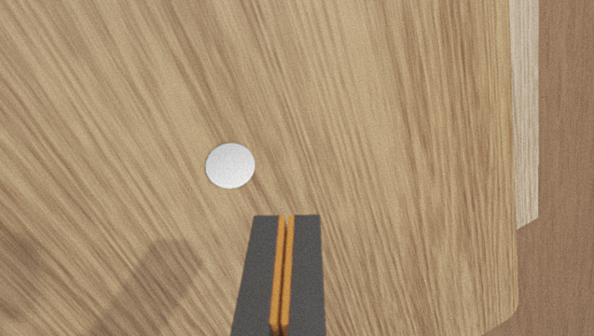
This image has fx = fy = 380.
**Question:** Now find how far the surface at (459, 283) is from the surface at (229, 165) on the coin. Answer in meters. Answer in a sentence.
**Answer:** My estimate is 0.22 m.

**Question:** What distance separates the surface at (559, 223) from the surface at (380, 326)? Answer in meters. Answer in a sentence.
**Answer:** My estimate is 2 m.

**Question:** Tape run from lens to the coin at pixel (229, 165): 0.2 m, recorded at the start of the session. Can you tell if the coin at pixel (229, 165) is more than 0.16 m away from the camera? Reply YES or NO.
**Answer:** YES

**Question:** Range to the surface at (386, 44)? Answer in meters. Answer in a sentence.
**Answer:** That's 0.2 m.

